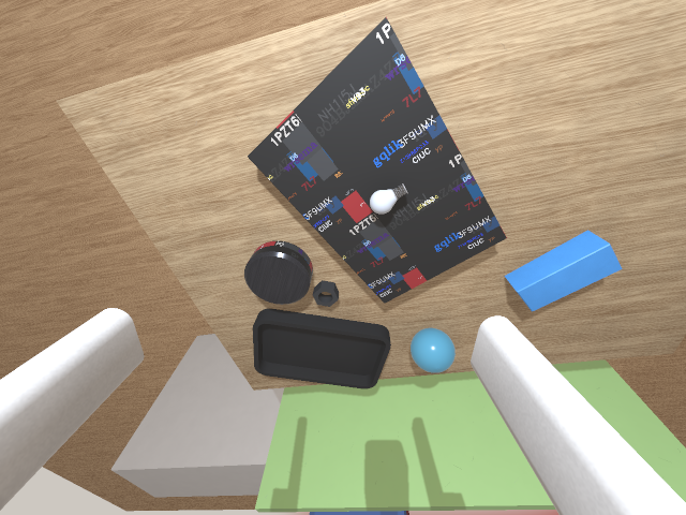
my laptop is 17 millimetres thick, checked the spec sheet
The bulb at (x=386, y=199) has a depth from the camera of 256 millimetres.
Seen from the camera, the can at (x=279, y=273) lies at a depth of 331 millimetres.
